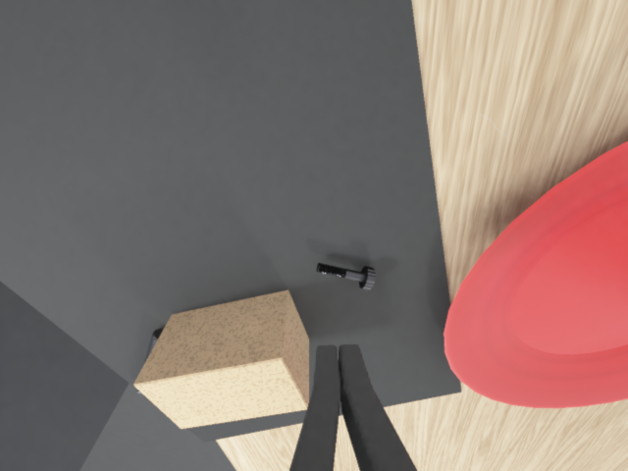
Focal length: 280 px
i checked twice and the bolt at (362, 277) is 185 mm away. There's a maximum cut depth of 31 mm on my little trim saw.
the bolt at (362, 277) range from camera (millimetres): 185
